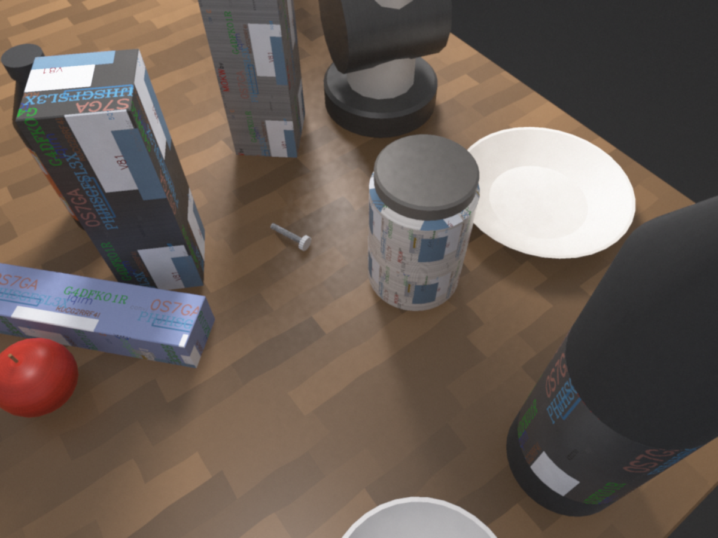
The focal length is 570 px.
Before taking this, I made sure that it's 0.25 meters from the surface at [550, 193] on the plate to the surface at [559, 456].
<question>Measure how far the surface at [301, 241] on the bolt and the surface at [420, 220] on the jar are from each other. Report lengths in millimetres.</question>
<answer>Around 131 mm</answer>
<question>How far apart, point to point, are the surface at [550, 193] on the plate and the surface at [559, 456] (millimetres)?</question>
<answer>250 mm</answer>
